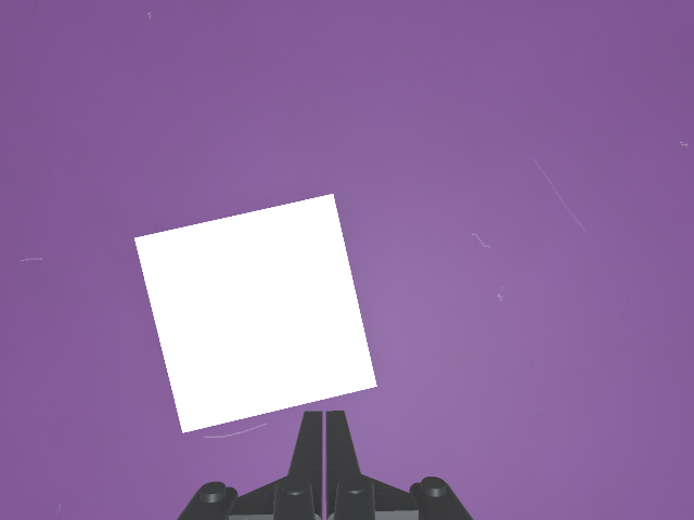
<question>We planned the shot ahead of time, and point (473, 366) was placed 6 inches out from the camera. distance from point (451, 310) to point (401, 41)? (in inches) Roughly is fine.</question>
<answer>around 3 inches</answer>
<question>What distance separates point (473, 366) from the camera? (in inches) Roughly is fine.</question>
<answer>6 inches</answer>
